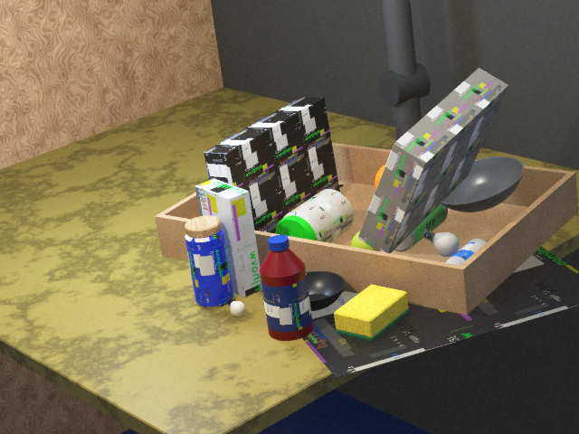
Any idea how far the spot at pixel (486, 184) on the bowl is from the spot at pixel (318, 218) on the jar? The distance is about 0.3 m.
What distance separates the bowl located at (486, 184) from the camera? Estimated at 2.25 m.
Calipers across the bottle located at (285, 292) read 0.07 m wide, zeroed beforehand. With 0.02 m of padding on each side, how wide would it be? That would be 0.11 m.
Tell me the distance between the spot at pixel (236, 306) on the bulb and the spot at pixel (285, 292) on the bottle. Straight line: 0.15 m.
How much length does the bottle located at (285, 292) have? It's 0.17 m long.
